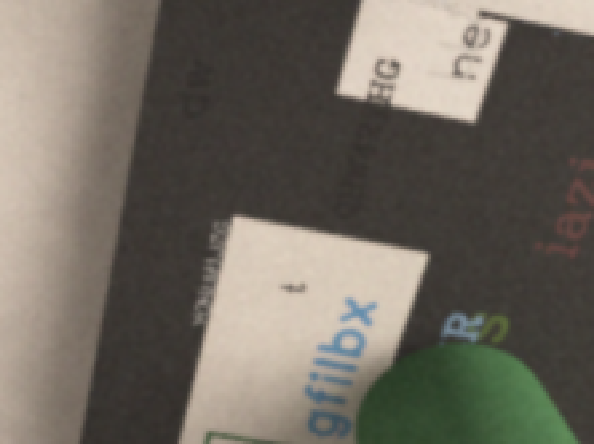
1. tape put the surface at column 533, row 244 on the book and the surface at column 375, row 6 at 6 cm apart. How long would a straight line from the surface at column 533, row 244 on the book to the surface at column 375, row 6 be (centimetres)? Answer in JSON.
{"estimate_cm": 6}
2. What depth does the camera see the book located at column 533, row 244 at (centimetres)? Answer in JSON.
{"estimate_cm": 16.7}
